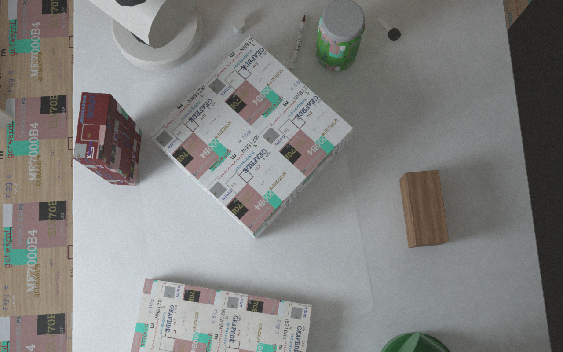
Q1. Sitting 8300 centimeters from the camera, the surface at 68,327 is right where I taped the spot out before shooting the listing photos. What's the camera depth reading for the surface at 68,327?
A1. 8300 centimeters can't be right. It looks like about 164.5 centimeters.

